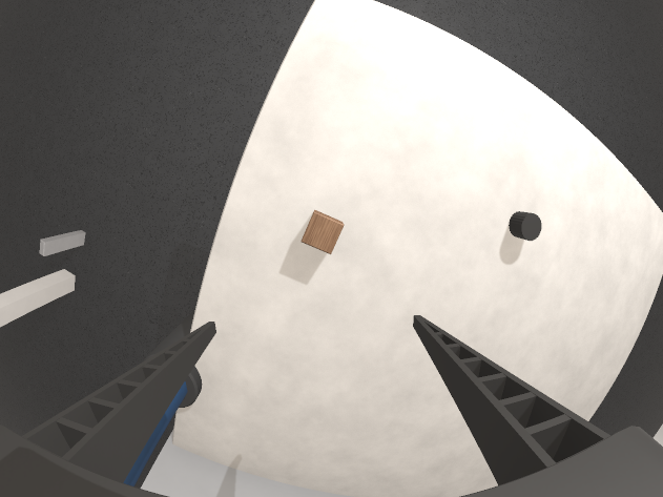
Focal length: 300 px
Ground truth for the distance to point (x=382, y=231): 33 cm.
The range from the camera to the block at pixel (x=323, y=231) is 29.5 cm.
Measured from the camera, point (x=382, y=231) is 33 cm away.
